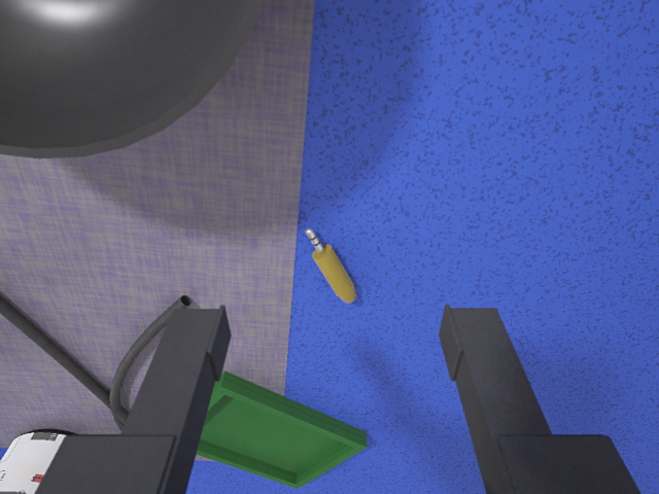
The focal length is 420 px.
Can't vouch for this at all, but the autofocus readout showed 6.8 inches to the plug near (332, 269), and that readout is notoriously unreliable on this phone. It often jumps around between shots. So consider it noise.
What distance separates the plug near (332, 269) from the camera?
7.6 inches
